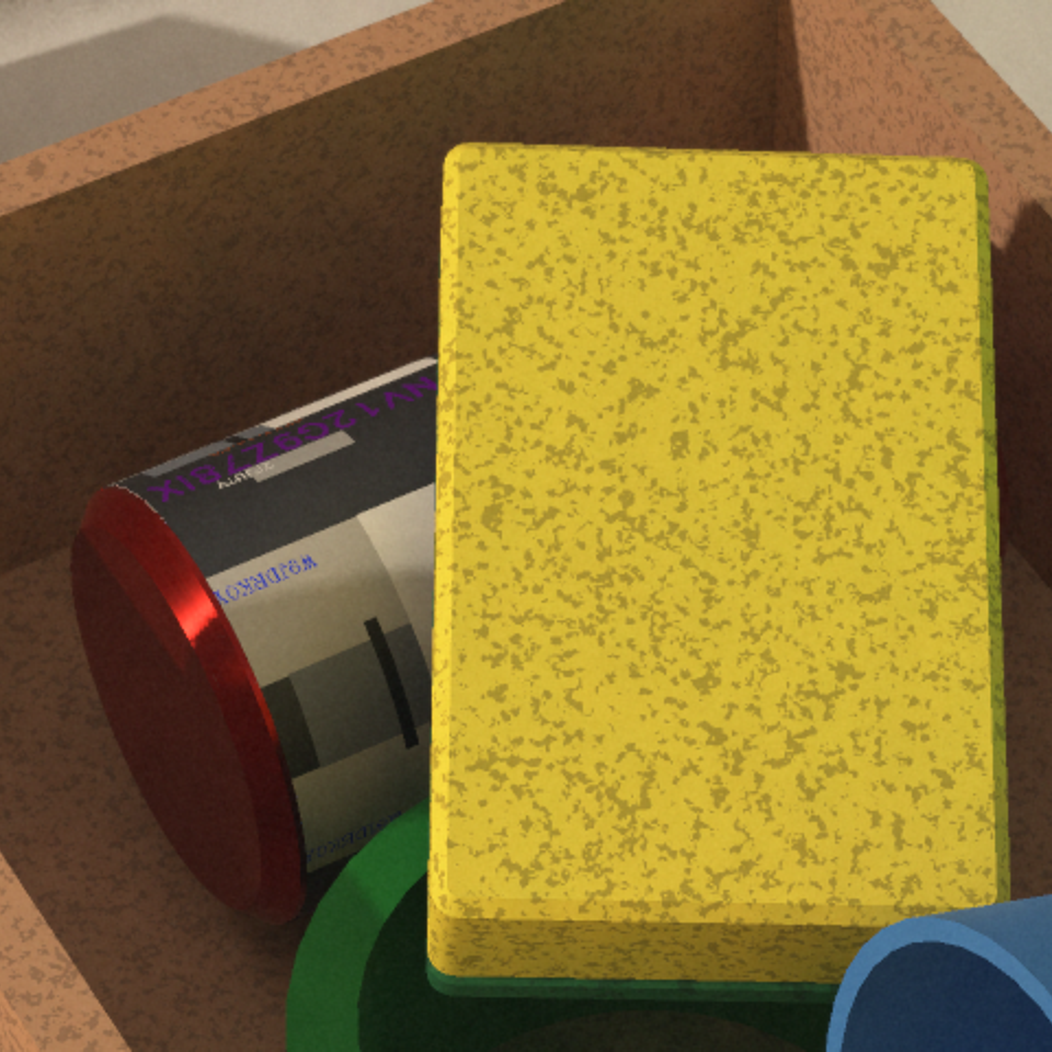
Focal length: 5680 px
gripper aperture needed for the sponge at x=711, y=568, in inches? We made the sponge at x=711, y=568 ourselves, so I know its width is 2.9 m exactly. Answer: 2.9 m can't be right. It looks like about 2.9 inches.
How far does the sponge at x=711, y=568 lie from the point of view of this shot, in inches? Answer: Roughly 29 inches.
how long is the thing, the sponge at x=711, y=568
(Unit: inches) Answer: Roughly 4.5 inches.
